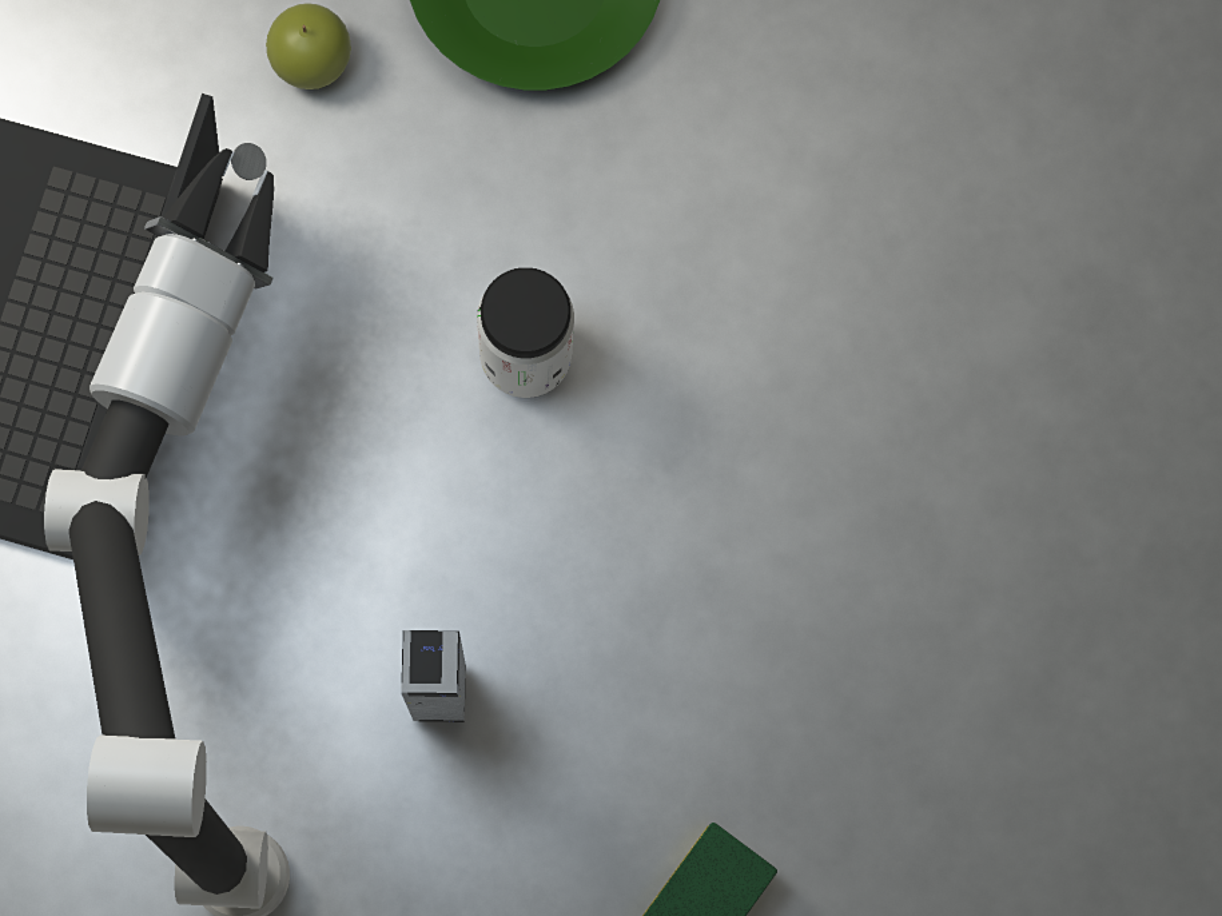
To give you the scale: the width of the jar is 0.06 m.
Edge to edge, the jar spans 0.06 m.
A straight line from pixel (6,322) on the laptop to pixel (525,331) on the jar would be 0.37 m long.
